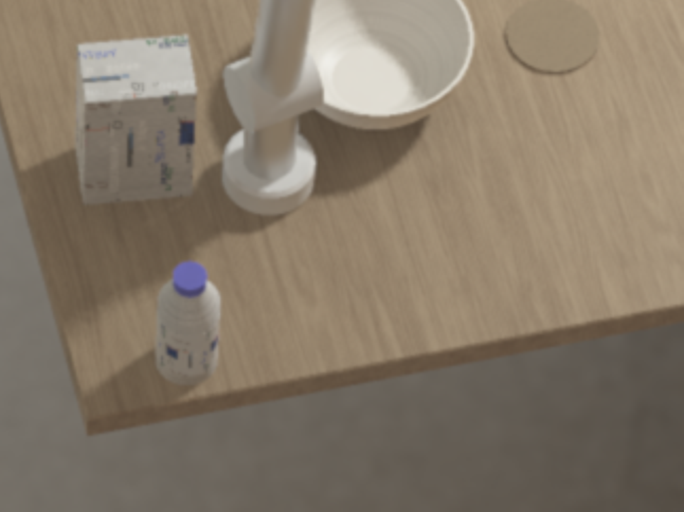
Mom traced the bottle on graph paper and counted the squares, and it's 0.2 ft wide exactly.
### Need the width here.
0.2 ft

